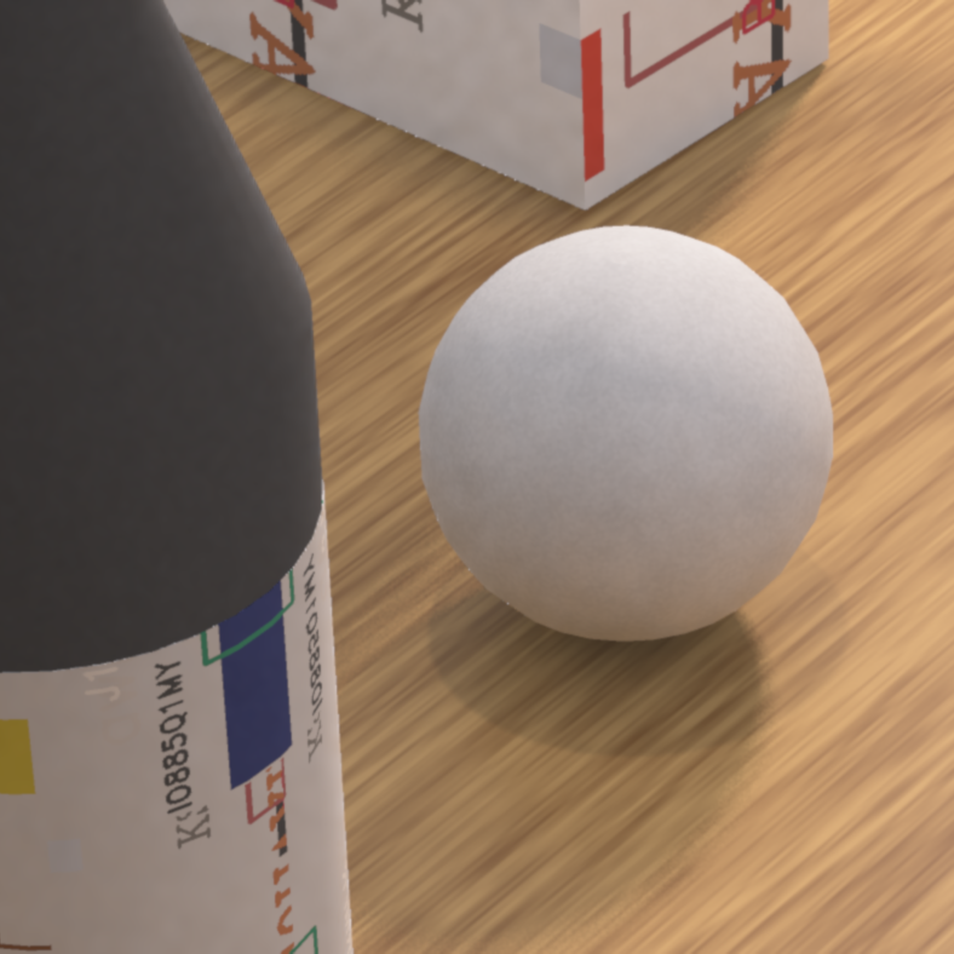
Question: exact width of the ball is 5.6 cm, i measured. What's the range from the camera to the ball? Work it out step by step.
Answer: Real size ≈ 5.6 cm (given)
Edge pixels: (420, 434), (832, 434)
Size in pixels = 832 - 420 = 412 px
Focal length ≈ 5380 px
Depth = focal length × real size / size in pixels = 5380 × 5.6 / 412 = 73.1 cm
